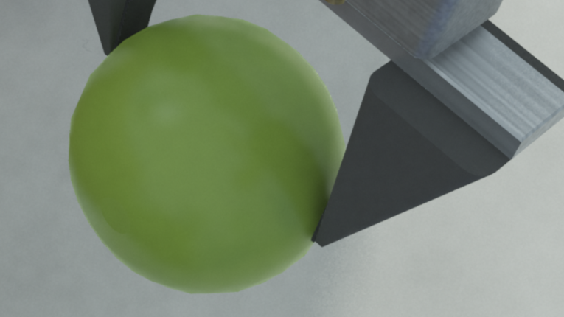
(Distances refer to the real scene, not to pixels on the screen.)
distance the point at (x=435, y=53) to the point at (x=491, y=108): 0.6 inches
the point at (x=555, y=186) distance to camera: 22.1 inches
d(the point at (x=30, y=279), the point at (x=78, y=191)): 8.1 inches
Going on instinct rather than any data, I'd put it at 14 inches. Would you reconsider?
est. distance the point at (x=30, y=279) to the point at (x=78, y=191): 8.1 inches
